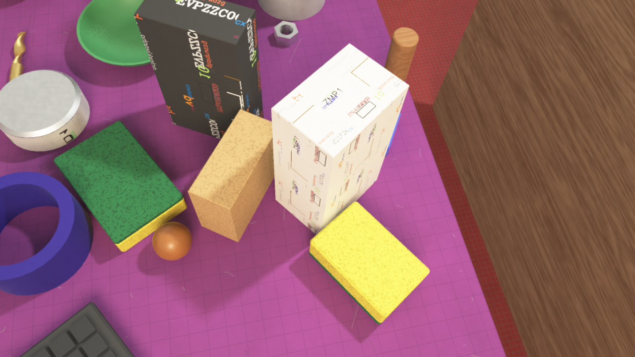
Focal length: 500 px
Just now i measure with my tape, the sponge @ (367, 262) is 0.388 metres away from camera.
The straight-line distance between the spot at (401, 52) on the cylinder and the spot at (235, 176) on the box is 0.192 metres.
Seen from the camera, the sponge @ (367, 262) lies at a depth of 0.388 metres.
